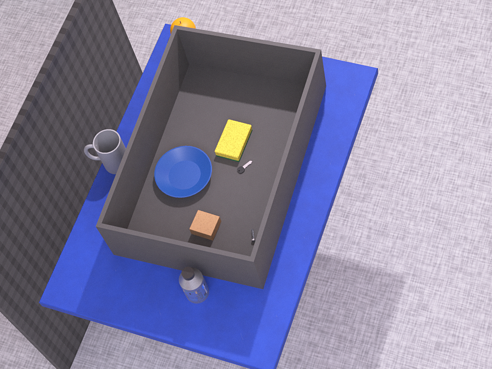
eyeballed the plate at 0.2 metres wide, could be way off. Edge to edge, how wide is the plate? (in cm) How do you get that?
Depth ≈ 273.7 cm
Edge pixels: (154, 171), (211, 171)
Apparent size = 211 - 154 = 57 px
Focal length ≈ 1050 px
Actual size = depth · apparent size / focal length = 273.7 · 57 / 1050 = 14.9 cm
